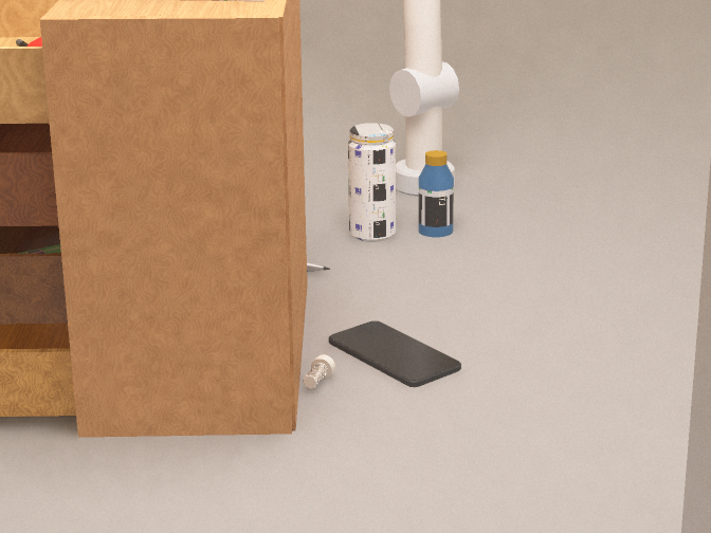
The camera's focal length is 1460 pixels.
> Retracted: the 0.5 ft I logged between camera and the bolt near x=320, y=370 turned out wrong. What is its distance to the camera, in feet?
5.2 ft.
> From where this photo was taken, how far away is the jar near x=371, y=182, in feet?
6.4 ft.
